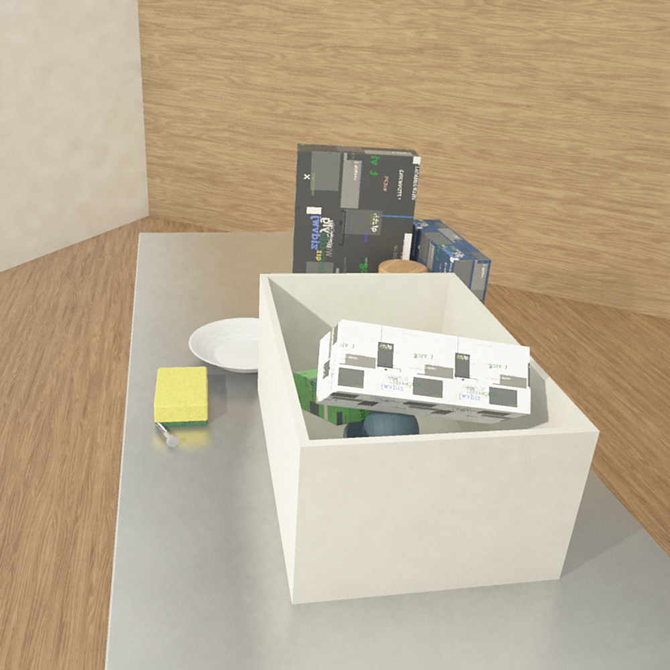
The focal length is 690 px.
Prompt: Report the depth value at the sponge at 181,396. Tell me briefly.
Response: Around 86.8 cm.

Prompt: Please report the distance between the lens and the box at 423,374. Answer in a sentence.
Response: It's roughly 61.9 cm from the lens.

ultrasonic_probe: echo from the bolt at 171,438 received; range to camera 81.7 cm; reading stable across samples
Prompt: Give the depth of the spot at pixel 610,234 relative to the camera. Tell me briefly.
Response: 327.3 cm from the camera.

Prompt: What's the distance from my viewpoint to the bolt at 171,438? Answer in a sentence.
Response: The depth is 81.7 cm.

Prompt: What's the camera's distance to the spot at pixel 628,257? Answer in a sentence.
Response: That's 328 cm.

